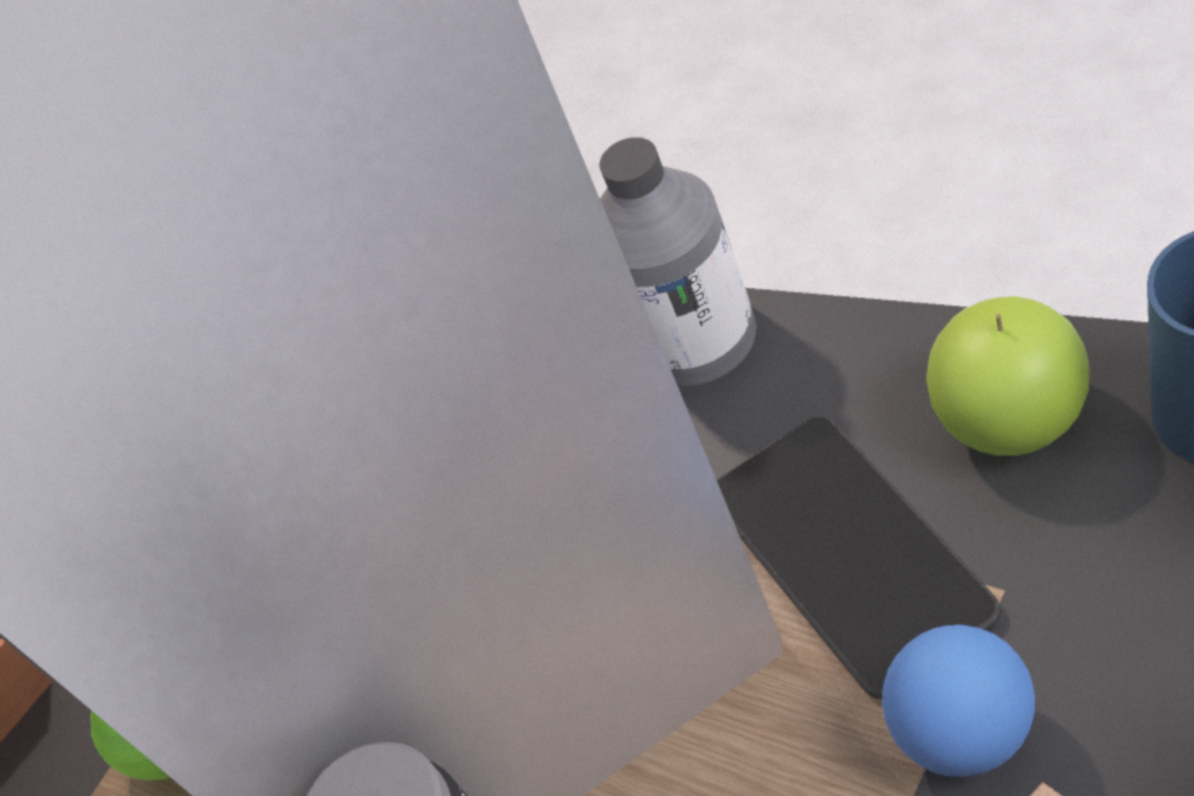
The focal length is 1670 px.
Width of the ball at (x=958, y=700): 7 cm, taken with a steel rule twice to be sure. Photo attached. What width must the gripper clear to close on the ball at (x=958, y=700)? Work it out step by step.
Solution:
Real span = 7.0 cm, as given
Answer: 7.0 cm
